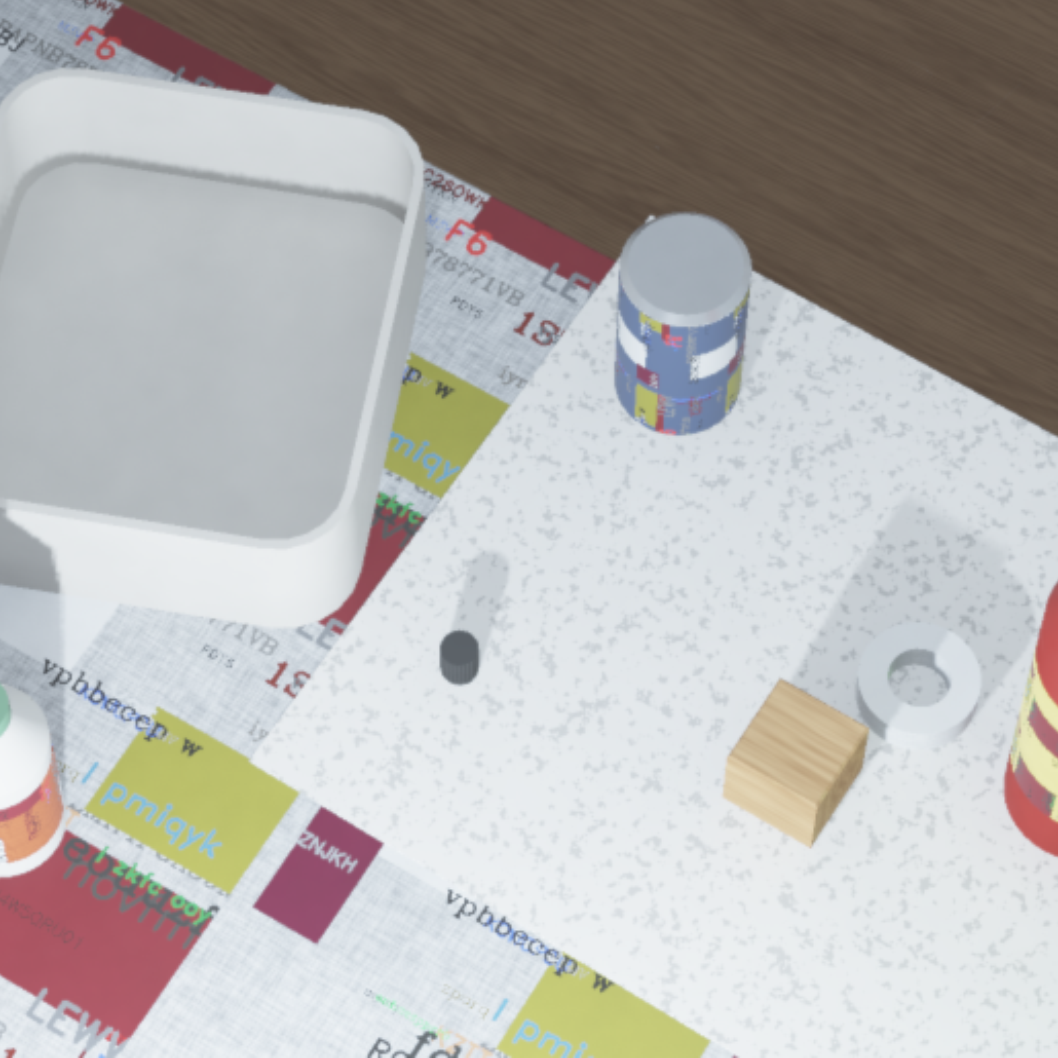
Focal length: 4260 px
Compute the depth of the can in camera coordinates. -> 2.1 metres
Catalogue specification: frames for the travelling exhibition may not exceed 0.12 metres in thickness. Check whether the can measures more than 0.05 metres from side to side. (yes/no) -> yes
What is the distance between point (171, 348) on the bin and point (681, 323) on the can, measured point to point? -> 0.29 metres
